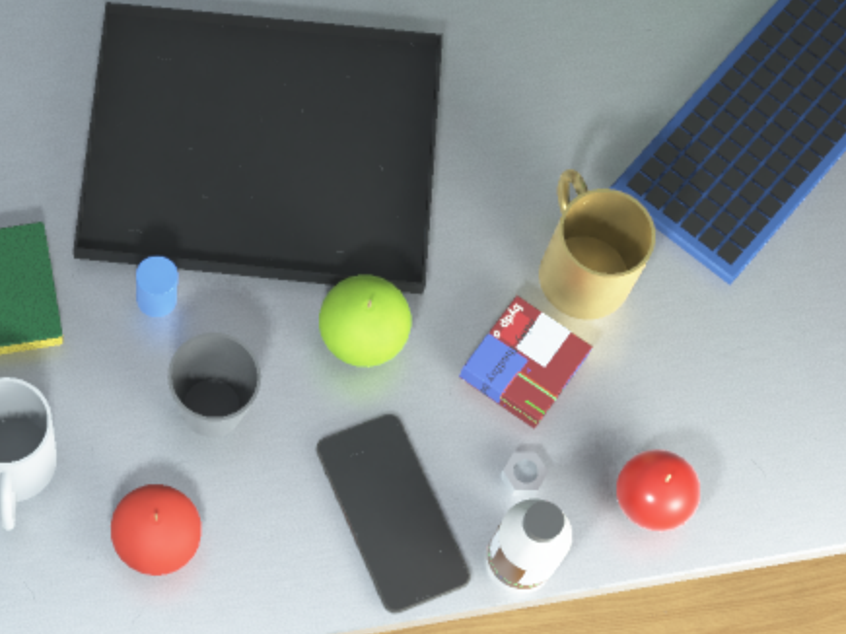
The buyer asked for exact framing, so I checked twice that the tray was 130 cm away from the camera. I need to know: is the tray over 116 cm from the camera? Yep.
